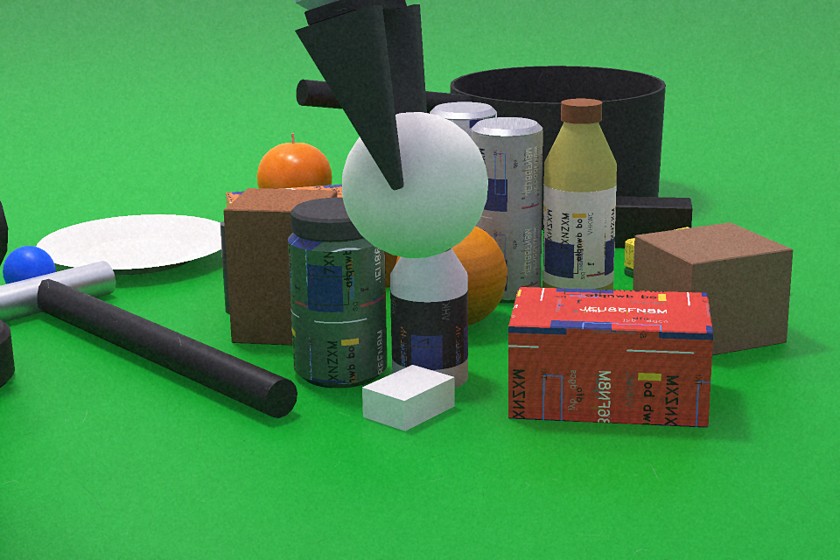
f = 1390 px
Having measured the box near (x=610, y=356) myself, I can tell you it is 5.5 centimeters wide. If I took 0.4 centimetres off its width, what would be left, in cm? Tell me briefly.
It works out to 5.1 centimetres.
